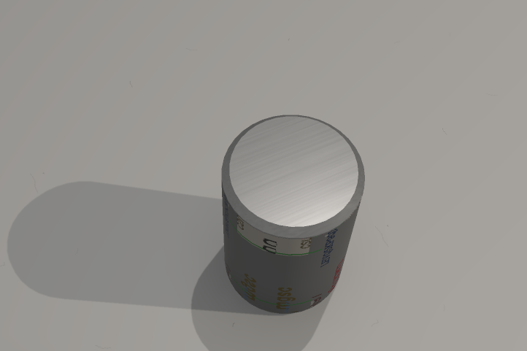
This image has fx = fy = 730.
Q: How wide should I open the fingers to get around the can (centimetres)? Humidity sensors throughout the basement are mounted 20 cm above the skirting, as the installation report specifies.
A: 6.9
